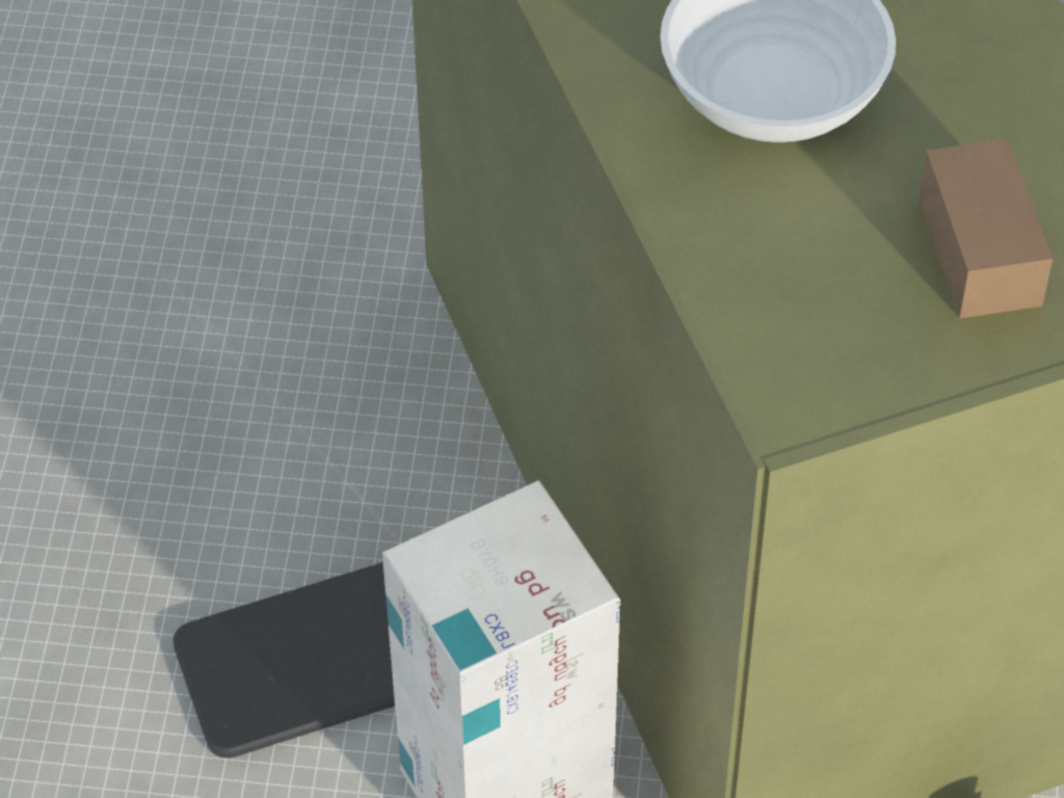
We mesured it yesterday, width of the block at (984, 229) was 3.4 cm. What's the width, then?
3.4 cm

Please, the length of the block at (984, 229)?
~5.7 cm

